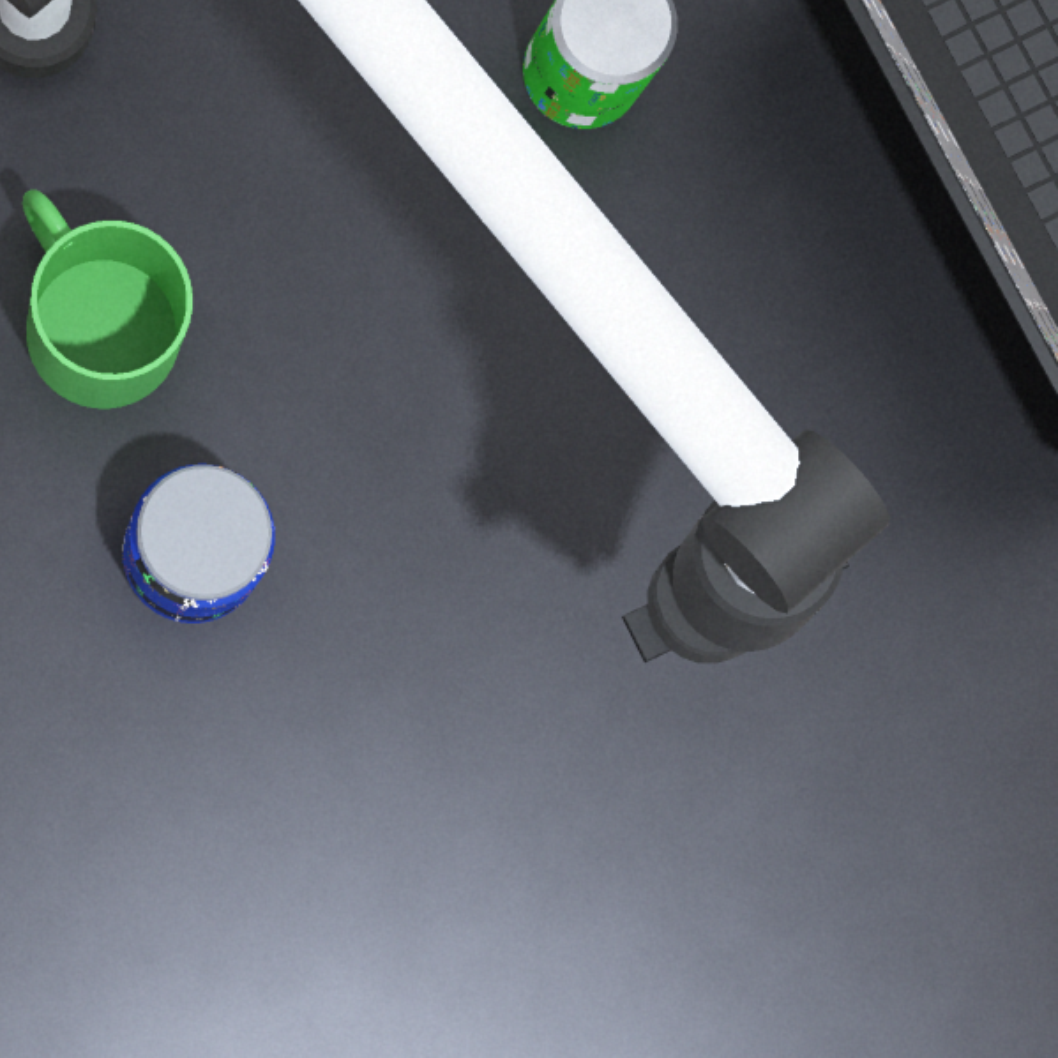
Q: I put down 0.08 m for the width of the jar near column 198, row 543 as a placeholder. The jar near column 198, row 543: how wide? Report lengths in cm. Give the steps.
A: Distance from the camera ≈ 230.0 cm
Endpoints: (135, 512), (262, 575)
Span in the image = √((262 - 135)² + (575 - 512)²) = 142 px
Focal length ≈ 4450 px
Actual span = distance from the camera · span in the image / focal length = 230.0 · 142 / 4450 = 7.3 cm
